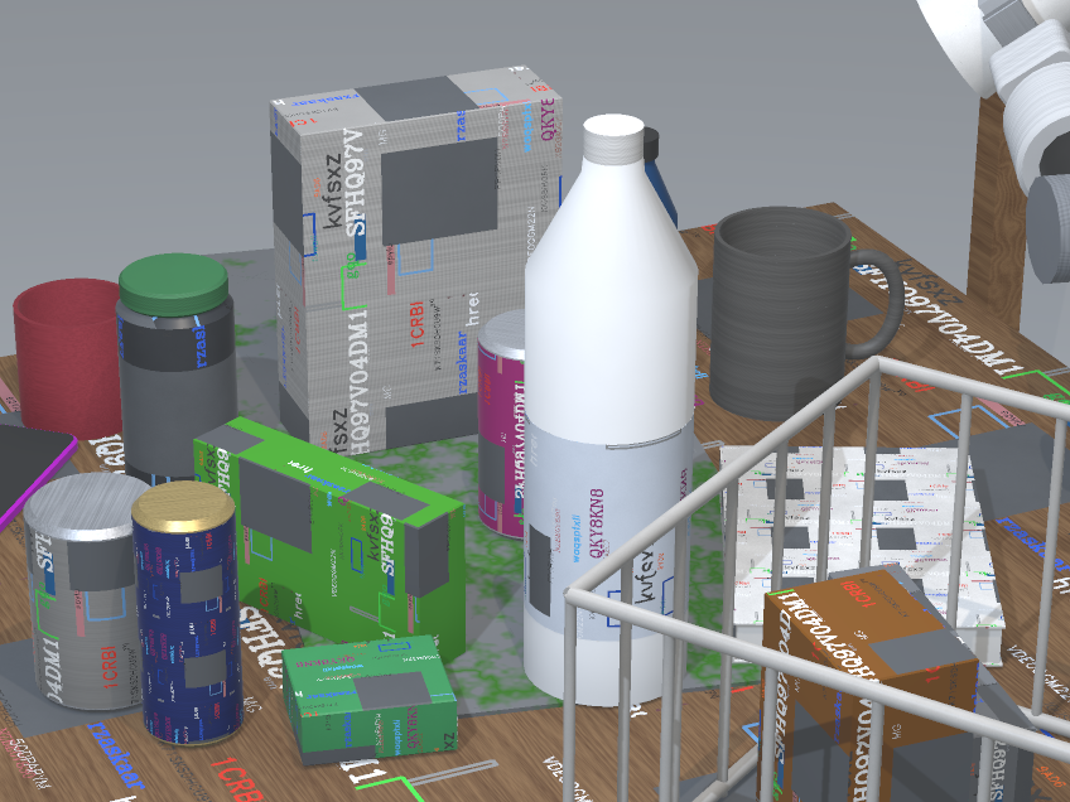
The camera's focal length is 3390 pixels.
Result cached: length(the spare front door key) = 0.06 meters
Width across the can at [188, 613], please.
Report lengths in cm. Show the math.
Depth ≈ 173.7 cm
Endpoints: (138, 616), (239, 612)
Apparent size = √((239 − 138)² + (616 − 612)²) = 101 px
Real size = depth × apparent size ÷ focal length = 173.7 × 101 ÷ 3390 = 5.2 cm
